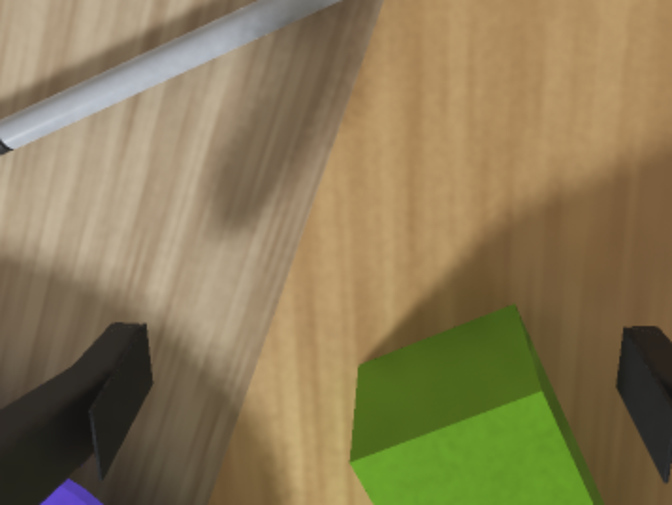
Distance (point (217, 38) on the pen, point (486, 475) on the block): 0.107 meters
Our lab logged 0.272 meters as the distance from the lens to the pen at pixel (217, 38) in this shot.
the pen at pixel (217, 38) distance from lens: 0.272 meters
